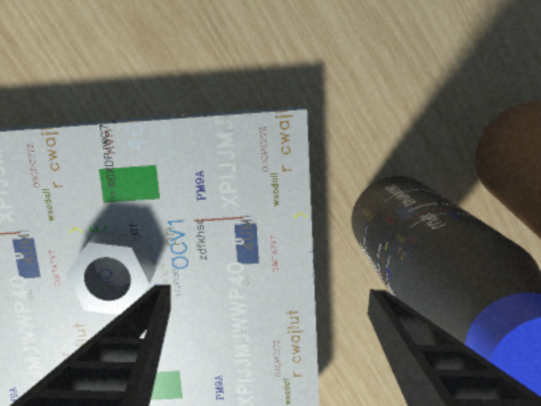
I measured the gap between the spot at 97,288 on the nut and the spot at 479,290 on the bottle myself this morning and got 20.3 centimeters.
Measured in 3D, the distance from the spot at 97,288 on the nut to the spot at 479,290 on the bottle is 20.3 centimeters.
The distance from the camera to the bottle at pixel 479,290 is 18.8 centimeters.
